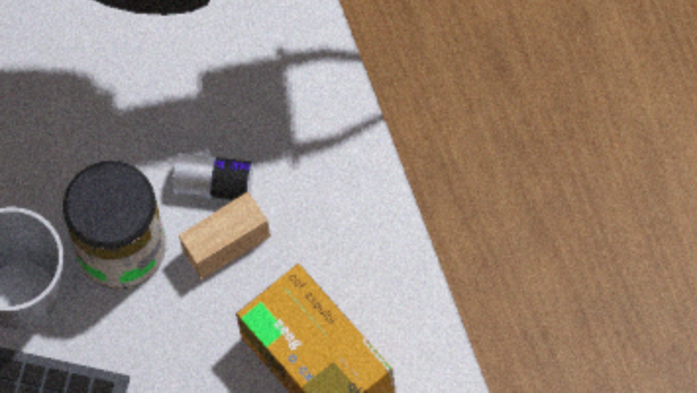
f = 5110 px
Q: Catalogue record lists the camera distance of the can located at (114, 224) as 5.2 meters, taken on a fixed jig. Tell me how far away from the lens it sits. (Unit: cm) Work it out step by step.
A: Distance from the camera = 520.0 cm (given)
There's nothing to calculate: the depth is 520.0 cm.
